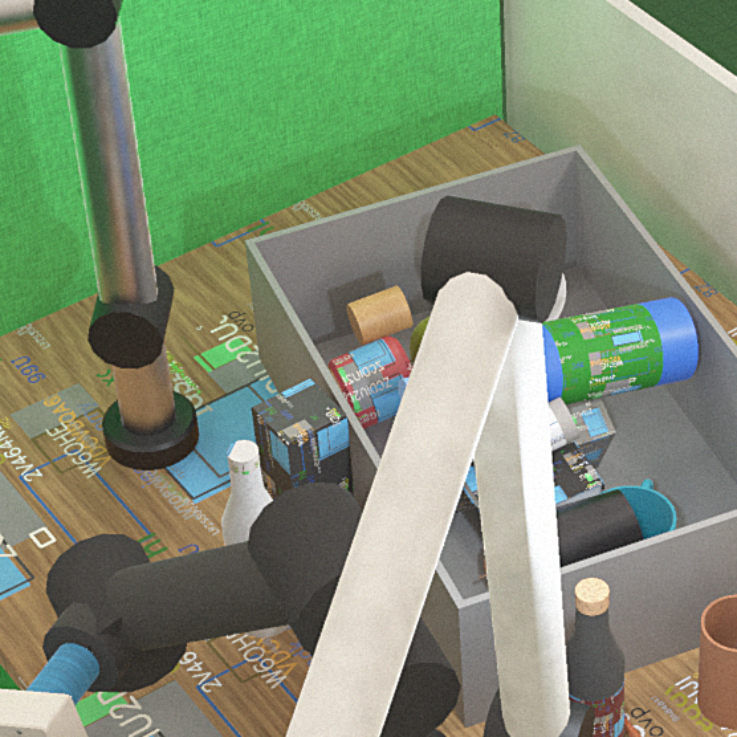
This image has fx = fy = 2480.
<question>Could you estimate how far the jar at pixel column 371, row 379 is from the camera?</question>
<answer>8.7 ft.</answer>
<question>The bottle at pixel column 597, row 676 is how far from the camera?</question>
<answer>7.3 ft.</answer>
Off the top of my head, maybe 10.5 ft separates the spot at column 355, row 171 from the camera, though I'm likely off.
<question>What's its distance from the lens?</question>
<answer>10 ft.</answer>
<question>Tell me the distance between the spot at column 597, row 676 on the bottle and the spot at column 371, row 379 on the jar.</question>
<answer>1.7 ft.</answer>
